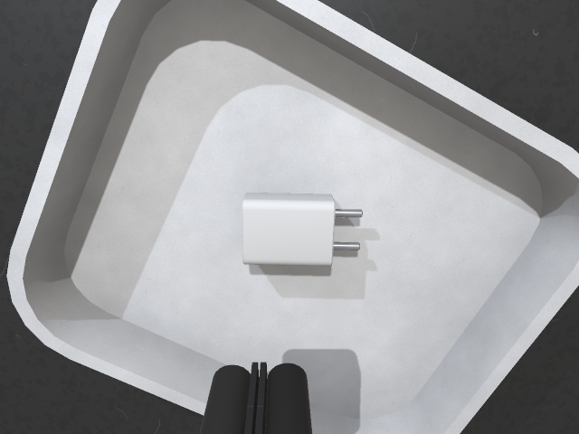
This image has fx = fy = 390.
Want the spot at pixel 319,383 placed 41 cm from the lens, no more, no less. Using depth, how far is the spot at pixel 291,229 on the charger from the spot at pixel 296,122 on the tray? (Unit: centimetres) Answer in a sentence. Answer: From the spot at pixel 291,229 on the charger to the spot at pixel 296,122 on the tray it is 5.8 cm.
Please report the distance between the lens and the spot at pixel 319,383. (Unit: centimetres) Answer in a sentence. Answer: The camera is separated from the spot at pixel 319,383 by 25.7 cm.
